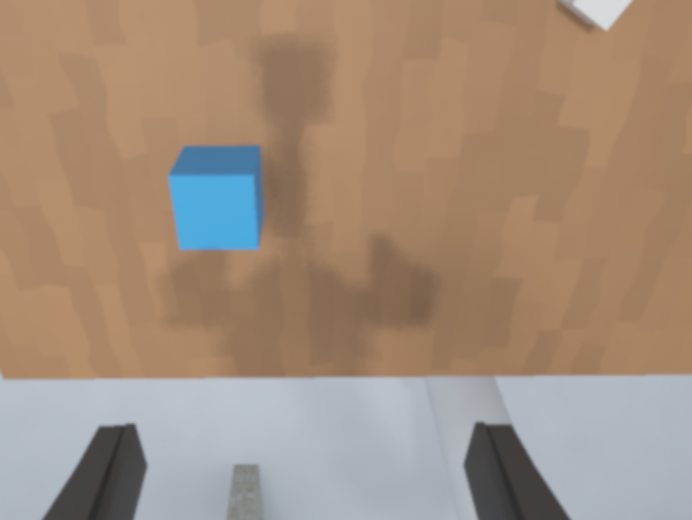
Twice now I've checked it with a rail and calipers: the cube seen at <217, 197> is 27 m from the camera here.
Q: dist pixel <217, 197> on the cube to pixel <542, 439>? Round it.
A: 1.75 m
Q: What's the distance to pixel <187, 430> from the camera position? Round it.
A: 1.7 m
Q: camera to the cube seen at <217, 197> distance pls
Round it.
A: It looks closer to 0.29 m, so I'd double-check that 27 m.
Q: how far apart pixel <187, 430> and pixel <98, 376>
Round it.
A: 1.39 m
